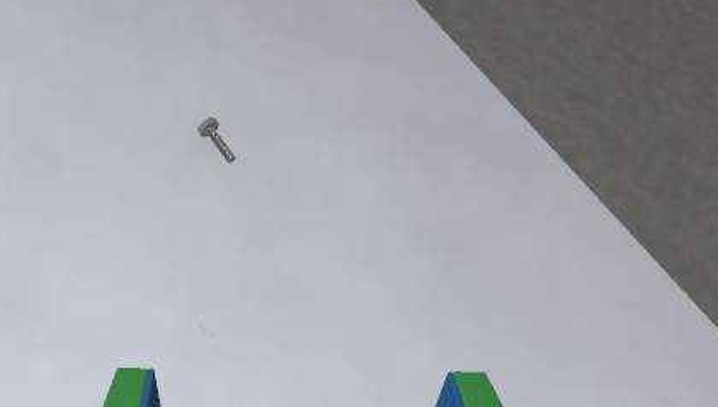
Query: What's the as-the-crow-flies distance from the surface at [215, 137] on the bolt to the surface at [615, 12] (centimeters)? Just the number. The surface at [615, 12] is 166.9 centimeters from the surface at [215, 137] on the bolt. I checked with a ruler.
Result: 166.9
